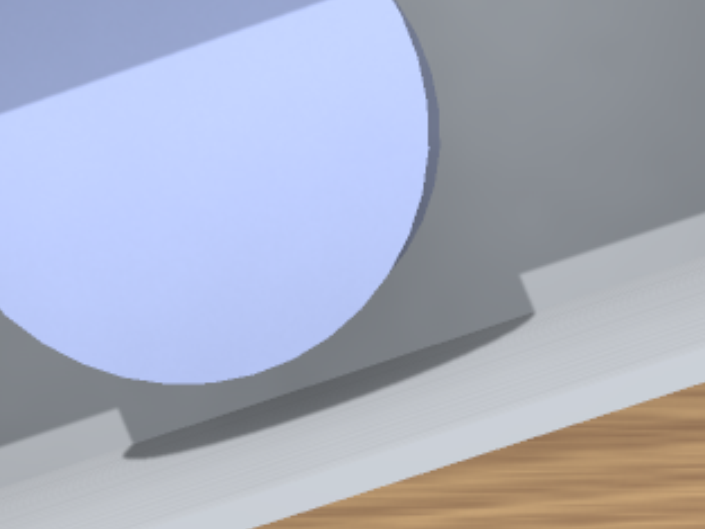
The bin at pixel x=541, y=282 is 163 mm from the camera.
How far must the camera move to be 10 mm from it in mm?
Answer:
153 mm.
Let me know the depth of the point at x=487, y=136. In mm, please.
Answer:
Approximately 162 mm.
